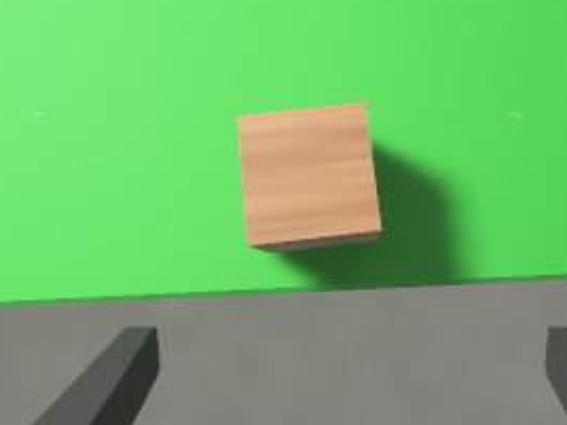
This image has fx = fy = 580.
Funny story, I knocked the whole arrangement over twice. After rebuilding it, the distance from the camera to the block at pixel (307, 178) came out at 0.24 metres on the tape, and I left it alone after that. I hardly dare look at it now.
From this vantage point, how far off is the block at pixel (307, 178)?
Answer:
0.24 metres.
